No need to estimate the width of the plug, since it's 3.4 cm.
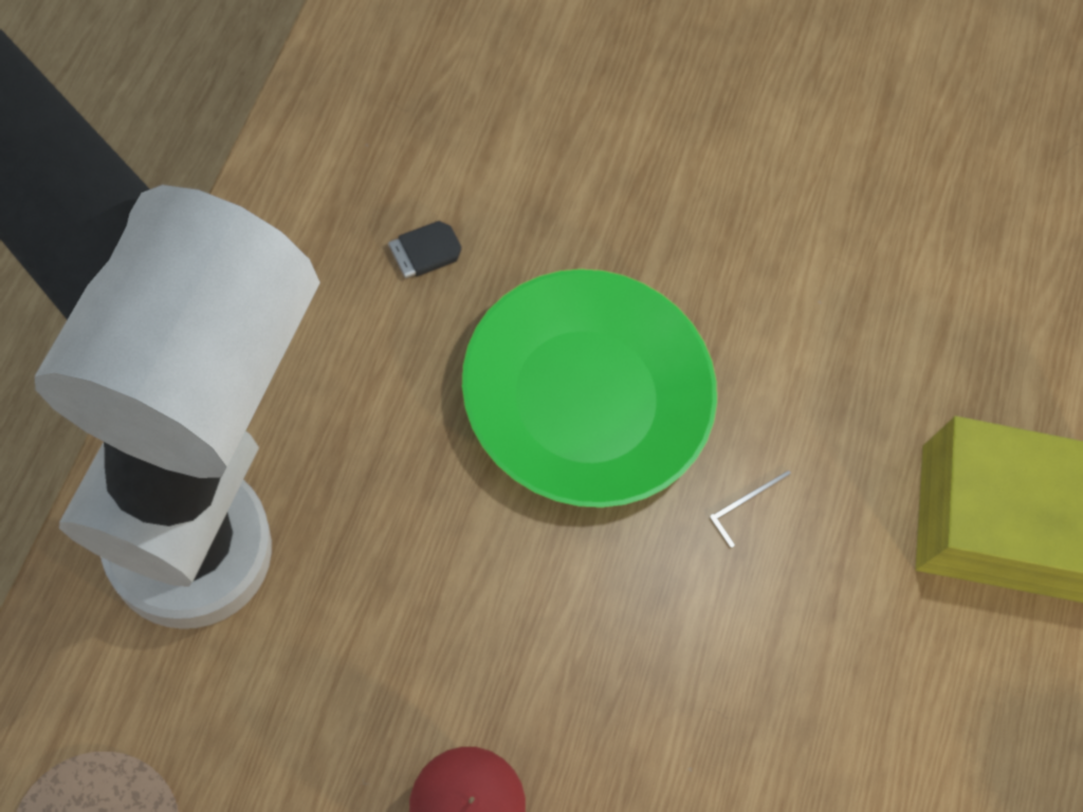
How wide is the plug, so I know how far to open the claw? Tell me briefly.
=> In reality, the plug is 3.4 cm wide.
